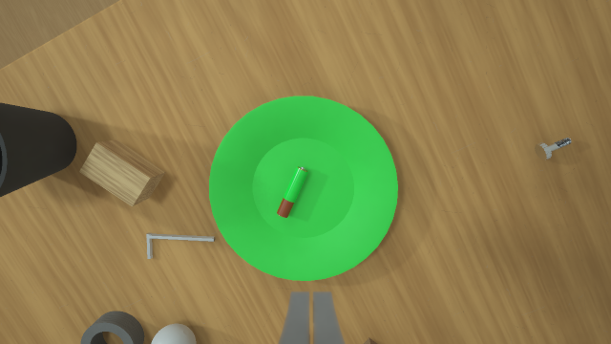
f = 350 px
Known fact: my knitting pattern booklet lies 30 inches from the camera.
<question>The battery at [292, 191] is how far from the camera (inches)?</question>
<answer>roughly 11.5 inches</answer>
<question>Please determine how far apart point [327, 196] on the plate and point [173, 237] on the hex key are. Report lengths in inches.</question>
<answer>roughly 5.6 inches</answer>
